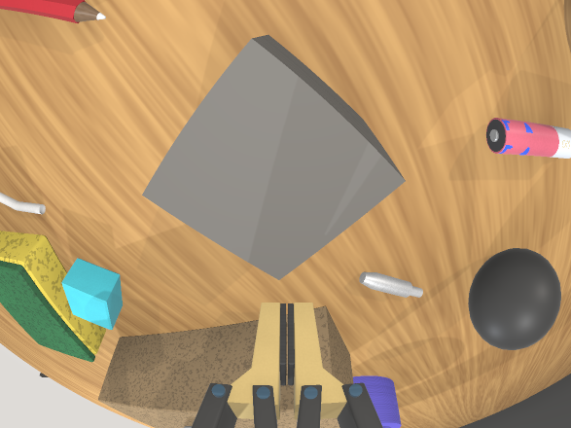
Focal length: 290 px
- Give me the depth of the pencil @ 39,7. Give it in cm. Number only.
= 5.8
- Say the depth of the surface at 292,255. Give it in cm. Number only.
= 7.6
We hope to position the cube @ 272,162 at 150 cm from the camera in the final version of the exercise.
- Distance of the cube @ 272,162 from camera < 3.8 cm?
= no
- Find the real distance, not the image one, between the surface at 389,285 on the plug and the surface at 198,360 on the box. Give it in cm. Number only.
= 12.2
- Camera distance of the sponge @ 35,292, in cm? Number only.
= 12
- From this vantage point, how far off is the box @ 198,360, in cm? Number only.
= 15.9
